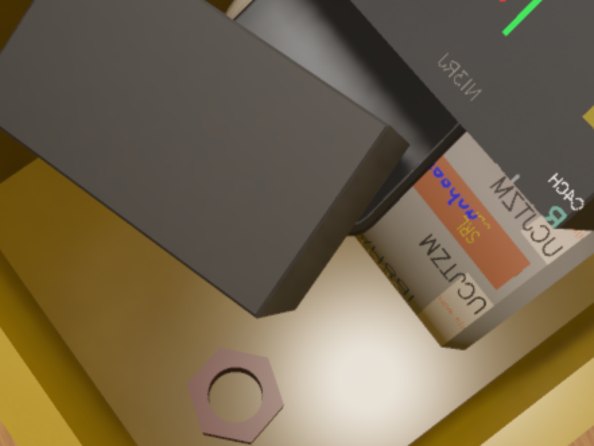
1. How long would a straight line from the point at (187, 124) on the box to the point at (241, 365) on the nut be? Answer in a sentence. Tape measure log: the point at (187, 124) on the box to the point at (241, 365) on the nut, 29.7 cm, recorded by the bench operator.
Measured point to point, the point at (187, 124) on the box and the point at (241, 365) on the nut are 29.7 cm apart.
